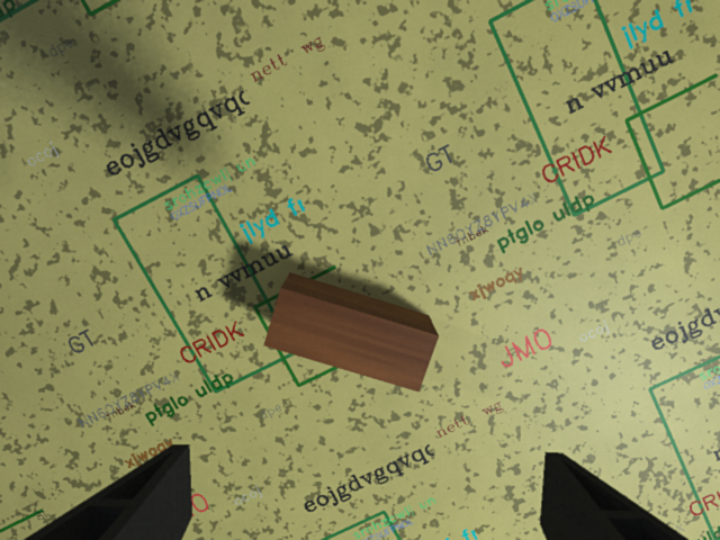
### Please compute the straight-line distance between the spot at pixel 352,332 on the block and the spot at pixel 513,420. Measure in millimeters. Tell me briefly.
100 mm

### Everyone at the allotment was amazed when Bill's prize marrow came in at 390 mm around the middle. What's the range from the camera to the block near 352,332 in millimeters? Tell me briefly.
Roughly 232 mm from the viewpoint.

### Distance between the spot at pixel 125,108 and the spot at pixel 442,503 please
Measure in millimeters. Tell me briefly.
approx 238 mm

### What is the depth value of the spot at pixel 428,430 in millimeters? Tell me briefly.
Somewhere near 275 mm.

